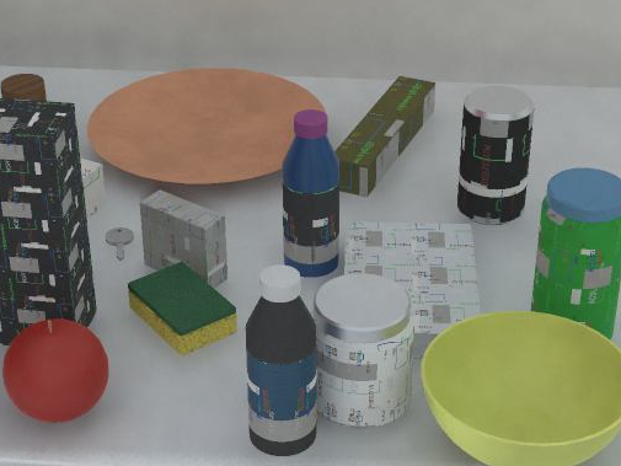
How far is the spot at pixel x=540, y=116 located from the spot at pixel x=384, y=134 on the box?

0.21 meters

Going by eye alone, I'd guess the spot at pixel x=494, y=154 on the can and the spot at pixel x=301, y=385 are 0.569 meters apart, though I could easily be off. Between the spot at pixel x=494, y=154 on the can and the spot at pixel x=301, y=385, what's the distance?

0.37 meters

